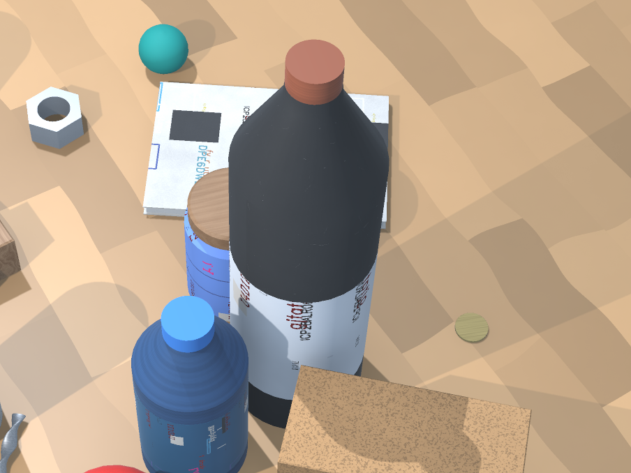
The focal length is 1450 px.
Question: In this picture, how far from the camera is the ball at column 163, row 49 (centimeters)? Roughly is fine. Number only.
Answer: 110

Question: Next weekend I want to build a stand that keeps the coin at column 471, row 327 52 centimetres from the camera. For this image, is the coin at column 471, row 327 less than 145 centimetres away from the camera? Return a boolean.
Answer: true

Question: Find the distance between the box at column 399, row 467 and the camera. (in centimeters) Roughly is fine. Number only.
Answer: 83

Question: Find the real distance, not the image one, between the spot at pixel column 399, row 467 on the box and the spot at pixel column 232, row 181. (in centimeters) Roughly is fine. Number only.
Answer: 20

